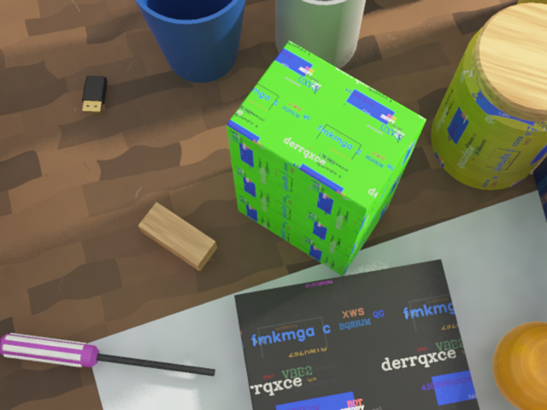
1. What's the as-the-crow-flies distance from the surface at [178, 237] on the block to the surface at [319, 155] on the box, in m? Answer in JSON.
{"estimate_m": 0.17}
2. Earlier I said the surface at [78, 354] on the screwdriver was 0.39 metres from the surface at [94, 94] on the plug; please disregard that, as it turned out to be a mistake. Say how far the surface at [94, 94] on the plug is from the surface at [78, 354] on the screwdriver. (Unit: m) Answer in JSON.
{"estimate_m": 0.206}
